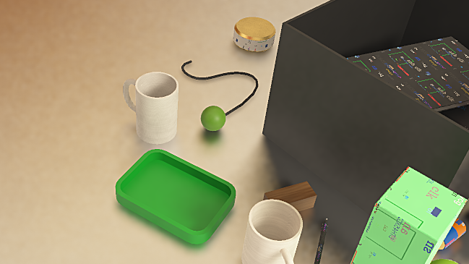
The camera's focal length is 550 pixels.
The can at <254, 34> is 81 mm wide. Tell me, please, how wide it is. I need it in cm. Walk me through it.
Physical span ≈ 8.1 cm (from the question)
So the width is 8.1 cm.
